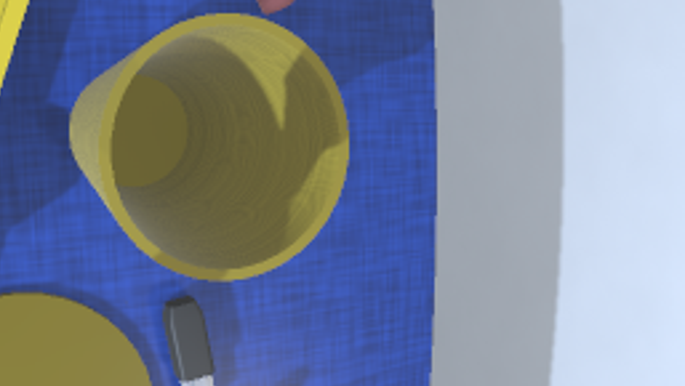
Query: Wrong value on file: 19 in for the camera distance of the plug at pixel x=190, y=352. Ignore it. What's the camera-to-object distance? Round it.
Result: Maybe 11 in.
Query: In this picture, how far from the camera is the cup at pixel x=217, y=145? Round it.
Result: That's 11 in.
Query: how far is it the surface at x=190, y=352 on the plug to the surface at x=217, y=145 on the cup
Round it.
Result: About 3 in, straight-line.
